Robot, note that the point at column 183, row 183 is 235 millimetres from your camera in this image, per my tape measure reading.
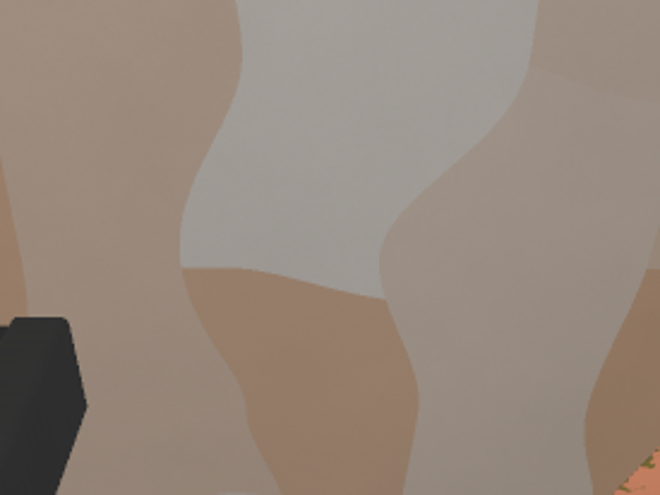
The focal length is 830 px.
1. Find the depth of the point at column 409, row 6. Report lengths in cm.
Approximately 20.9 centimeters.
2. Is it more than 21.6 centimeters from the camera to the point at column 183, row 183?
Yes.
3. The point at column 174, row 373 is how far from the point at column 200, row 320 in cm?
Approximately 2.4 centimeters.
